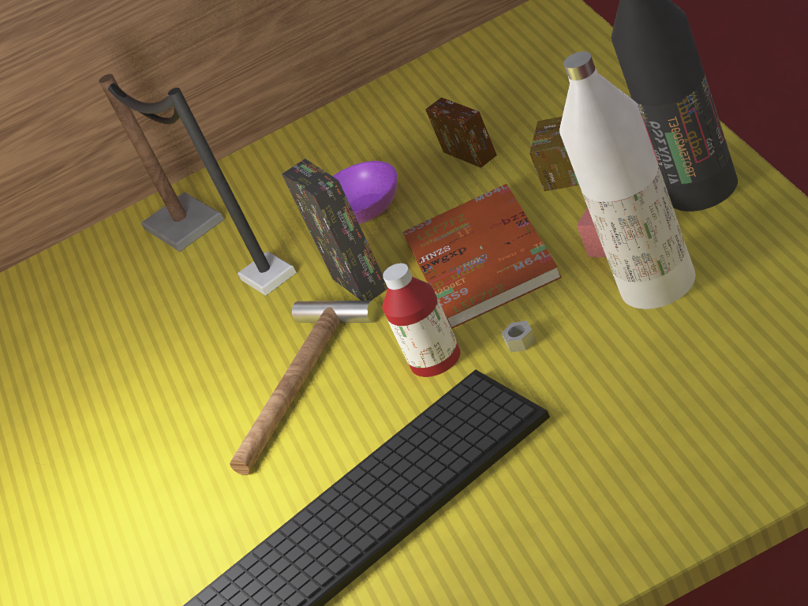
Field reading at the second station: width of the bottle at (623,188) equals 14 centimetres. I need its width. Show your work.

True span ≈ 14.0 cm (from the question)
Answer: 14.0 cm
